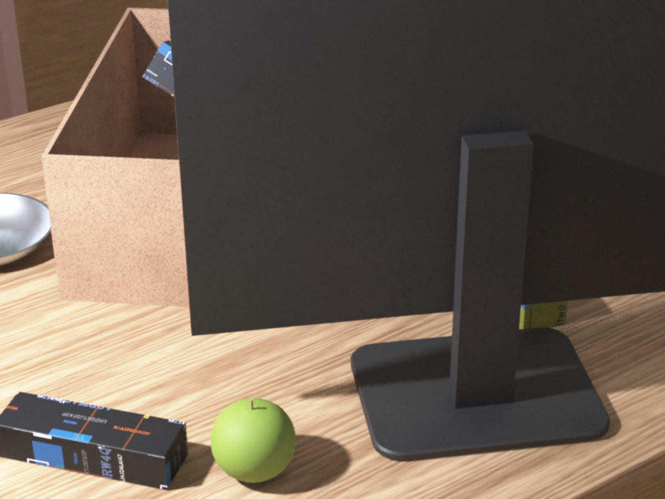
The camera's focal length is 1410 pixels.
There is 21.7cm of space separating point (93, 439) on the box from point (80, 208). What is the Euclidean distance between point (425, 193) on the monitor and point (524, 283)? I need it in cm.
10.6cm

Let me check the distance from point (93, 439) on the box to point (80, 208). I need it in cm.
21.7cm

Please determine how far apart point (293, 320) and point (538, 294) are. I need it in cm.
17.2cm

